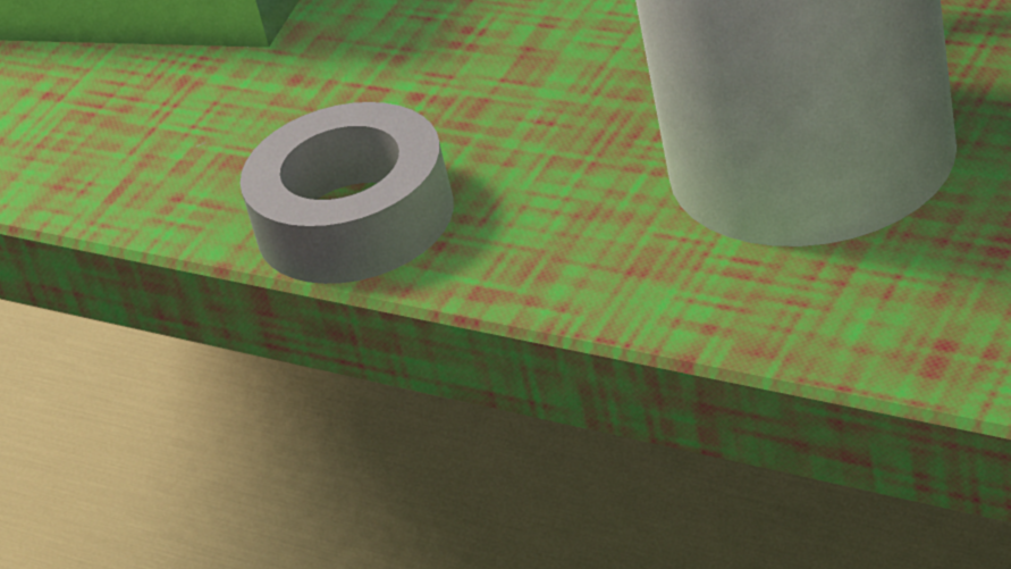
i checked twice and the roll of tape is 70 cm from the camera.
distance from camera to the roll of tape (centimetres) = 70
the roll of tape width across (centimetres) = 5.4
